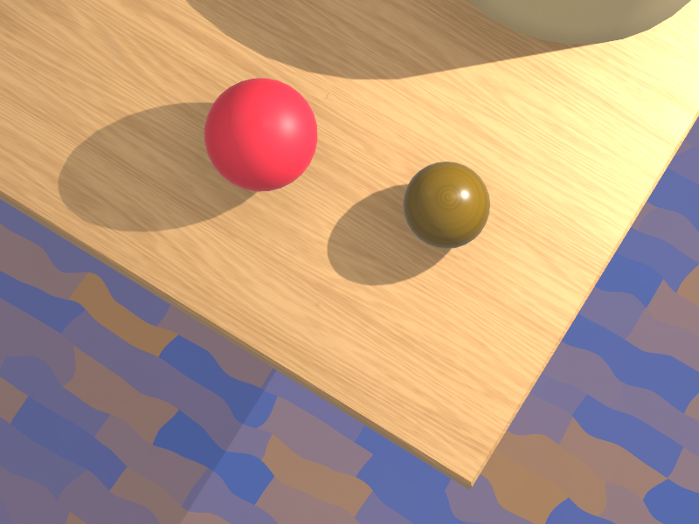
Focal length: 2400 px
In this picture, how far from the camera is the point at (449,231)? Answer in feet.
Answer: about 4.6 feet
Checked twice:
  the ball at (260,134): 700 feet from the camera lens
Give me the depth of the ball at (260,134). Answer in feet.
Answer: About 4.5 feet, going by the photo. Is 700 feet a typo?
